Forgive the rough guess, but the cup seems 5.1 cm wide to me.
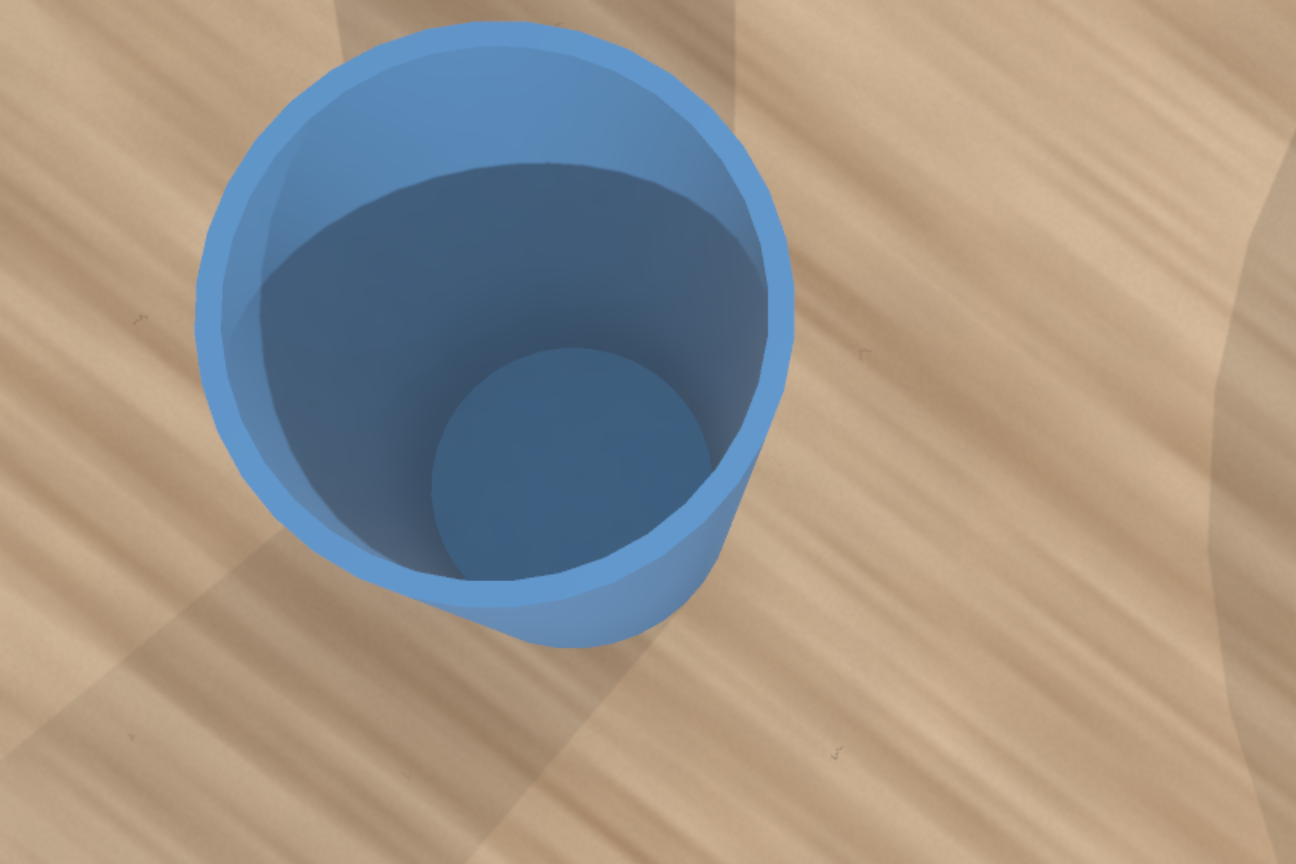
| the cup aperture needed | 6.8 cm. |
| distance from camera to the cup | 45.5 cm. |
